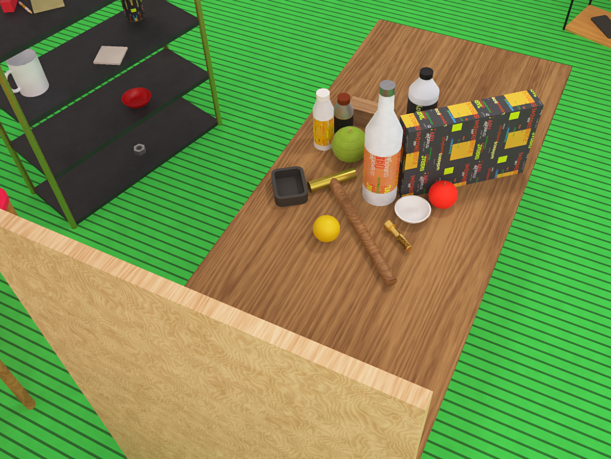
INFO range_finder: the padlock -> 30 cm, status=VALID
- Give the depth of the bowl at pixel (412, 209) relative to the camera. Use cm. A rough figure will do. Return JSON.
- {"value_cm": 142}
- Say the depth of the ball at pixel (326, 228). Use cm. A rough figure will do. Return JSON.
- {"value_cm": 134}
